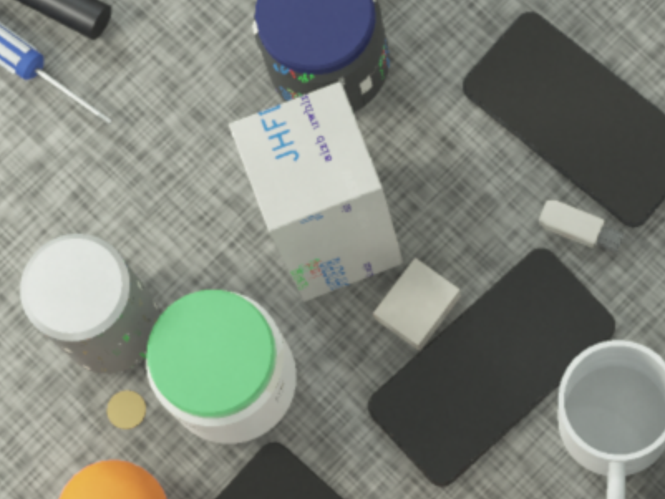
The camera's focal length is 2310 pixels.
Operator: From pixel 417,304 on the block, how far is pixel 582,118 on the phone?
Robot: 0.17 m
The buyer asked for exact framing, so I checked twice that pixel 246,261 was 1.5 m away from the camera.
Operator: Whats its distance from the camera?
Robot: 1.5 m
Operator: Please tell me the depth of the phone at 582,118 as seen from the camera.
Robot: 1.49 m
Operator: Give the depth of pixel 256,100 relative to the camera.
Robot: 1.52 m
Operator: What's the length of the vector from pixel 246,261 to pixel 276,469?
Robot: 0.14 m
